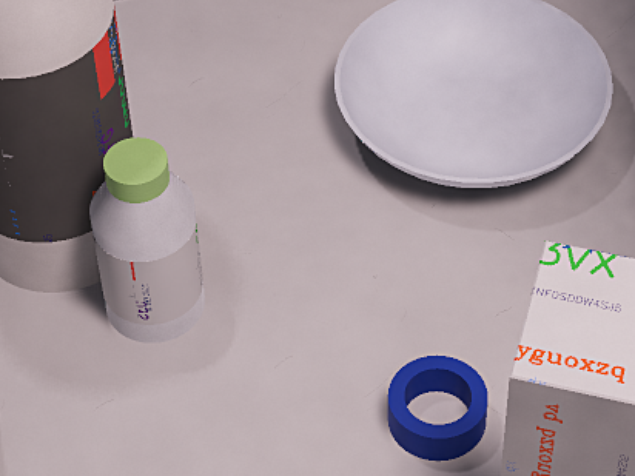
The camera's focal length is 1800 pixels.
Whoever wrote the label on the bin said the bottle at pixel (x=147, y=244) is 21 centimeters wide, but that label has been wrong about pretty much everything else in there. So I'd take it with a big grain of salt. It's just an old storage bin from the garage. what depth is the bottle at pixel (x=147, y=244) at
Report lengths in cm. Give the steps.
Physical size ≈ 4.7 cm
Endpoints: (97, 248), (195, 231)
Apparent size = sqrt((195 - 97)^2 + (248 - 231)^2) = 99 px
Depth = focal length * physical size / apparent size = 1800 * 4.7 / 99 = 85.5 cm
